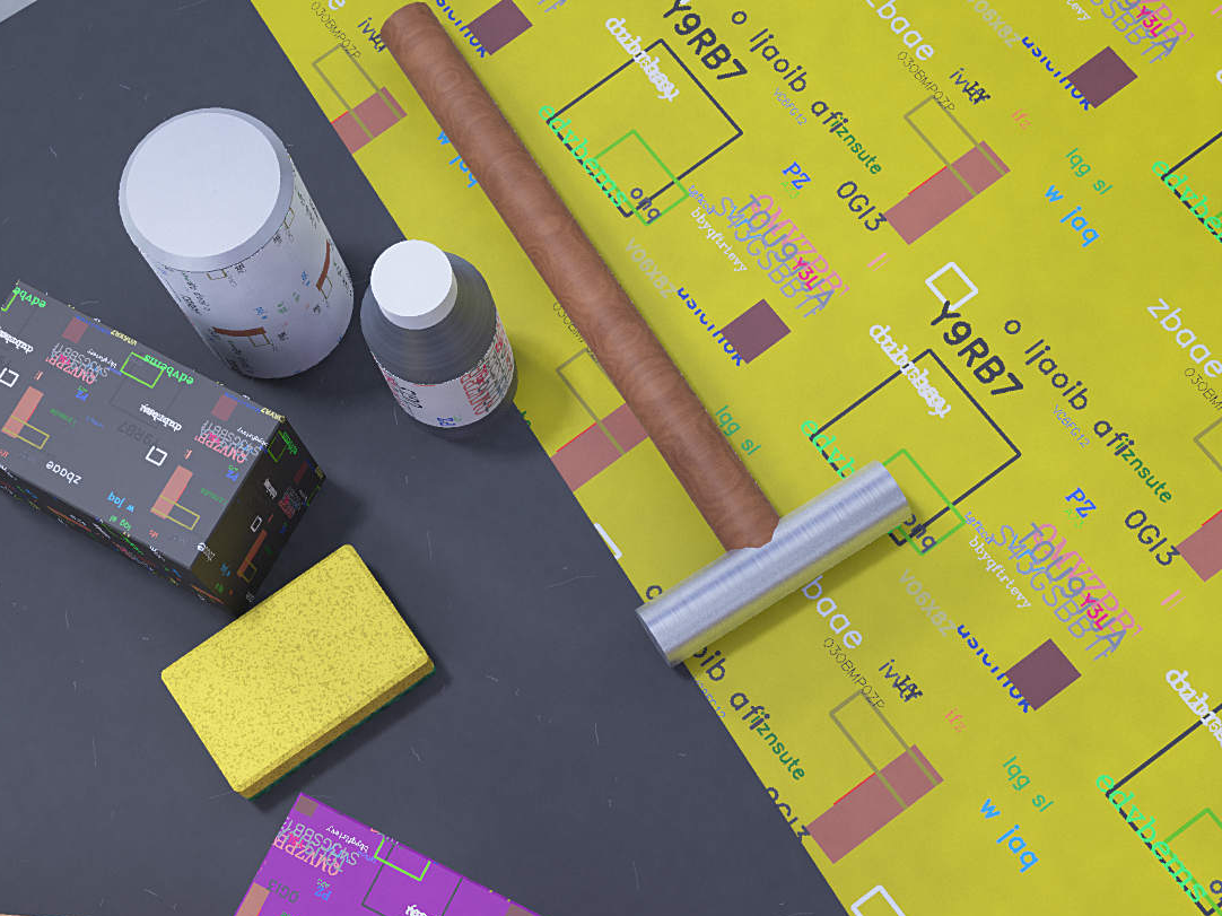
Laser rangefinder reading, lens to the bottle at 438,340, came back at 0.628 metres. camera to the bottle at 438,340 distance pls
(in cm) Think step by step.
Distance from the camera = 62.8 cm (given)
There's nothing to calculate: the depth is 62.8 cm.
